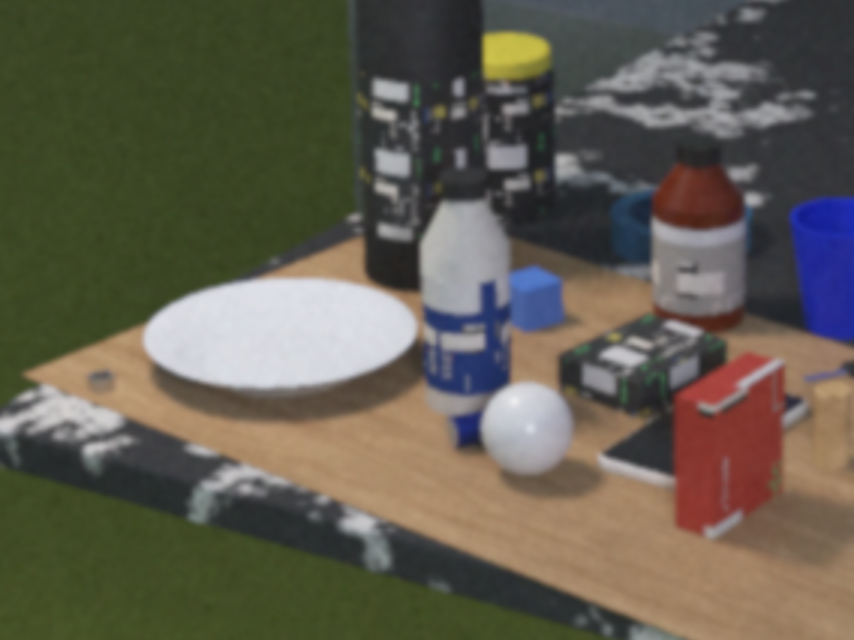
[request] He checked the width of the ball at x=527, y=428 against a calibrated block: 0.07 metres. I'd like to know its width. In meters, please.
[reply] 0.07 metres.
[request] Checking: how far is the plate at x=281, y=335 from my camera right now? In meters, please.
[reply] 2.84 metres.
